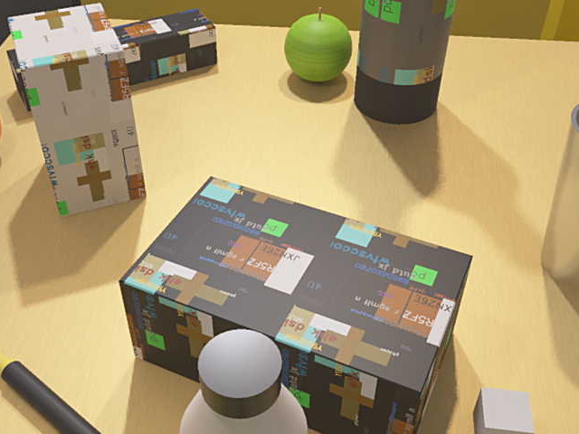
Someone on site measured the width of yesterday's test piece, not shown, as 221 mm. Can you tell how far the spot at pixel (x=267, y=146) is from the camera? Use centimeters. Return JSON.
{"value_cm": 59.5}
